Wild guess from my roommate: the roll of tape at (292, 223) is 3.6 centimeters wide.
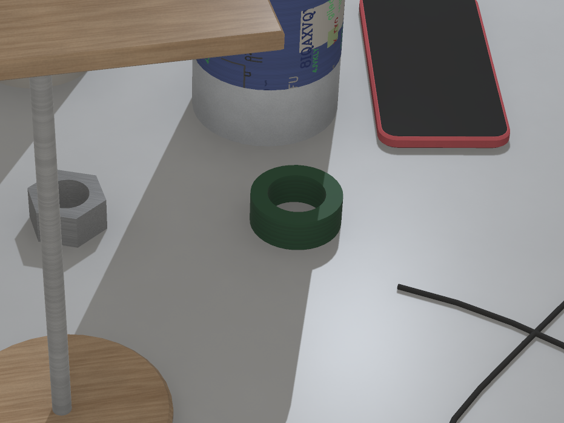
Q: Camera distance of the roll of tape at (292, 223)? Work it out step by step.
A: Real size ~ 4.9 cm
Endpoints: (250, 205), (341, 209)
Apparent size = sqrt((341 - 250)**2 + (209 - 205)**2) = 91 px
Focal length ~ 1650 px
Depth = focal length * real size / apparent size = 1650 * 4.9 / 91 = 88.8 cm
